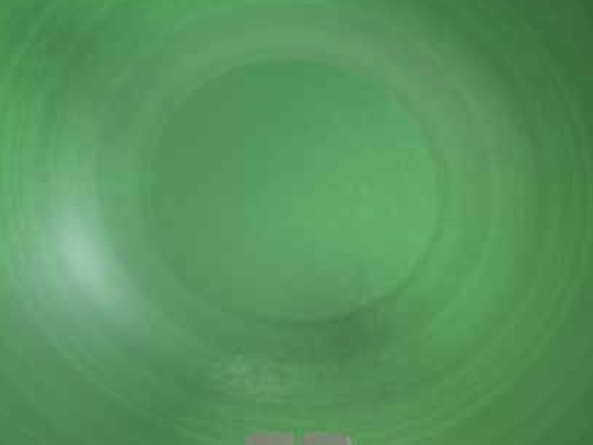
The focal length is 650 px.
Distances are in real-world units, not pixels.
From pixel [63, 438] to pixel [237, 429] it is 49 millimeters.
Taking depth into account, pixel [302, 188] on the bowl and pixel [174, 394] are 74 millimeters apart.
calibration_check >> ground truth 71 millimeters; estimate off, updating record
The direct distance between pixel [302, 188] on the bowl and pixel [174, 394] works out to 71 millimeters.
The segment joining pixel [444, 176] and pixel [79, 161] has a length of 93 millimeters.
